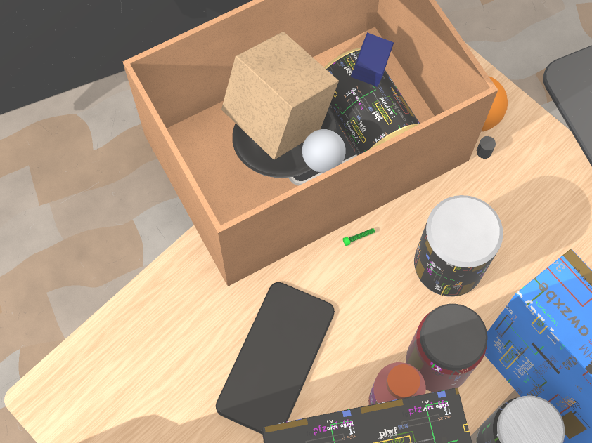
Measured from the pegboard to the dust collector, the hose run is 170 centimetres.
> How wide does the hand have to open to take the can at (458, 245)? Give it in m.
0.071 metres
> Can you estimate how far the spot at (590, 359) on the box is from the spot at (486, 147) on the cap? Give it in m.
0.324 metres
